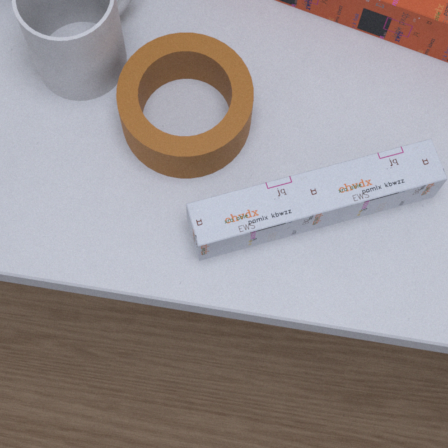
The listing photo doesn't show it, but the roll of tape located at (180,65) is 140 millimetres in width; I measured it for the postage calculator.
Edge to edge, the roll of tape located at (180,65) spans 140 millimetres.
